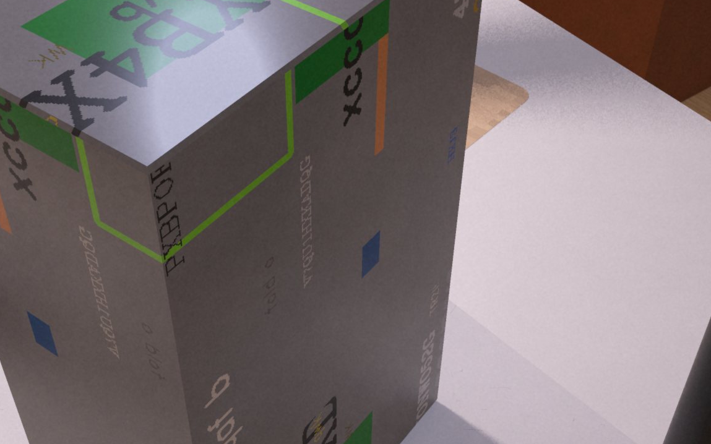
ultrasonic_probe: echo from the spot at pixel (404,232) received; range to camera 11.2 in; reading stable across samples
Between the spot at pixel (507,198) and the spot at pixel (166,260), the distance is 30.6 in.
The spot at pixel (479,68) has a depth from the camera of 43.4 in.
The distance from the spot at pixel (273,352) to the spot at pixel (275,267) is 1.1 in.
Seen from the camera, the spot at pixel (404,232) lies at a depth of 11.2 in.
